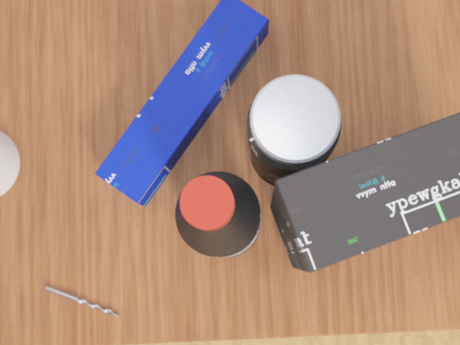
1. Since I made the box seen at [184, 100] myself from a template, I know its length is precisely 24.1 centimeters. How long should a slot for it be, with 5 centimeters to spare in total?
29.1 centimeters
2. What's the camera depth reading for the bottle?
42.4 centimeters
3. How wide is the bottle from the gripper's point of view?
7 centimeters
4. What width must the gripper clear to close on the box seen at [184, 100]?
6.3 centimeters
